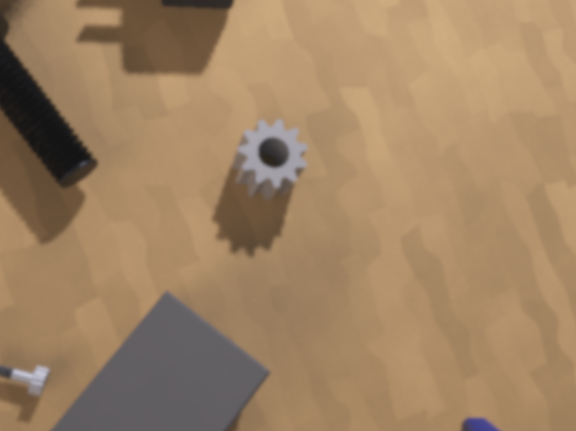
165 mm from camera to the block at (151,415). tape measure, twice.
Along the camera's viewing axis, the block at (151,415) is 165 mm out.
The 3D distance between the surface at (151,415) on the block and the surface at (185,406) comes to 7 mm.
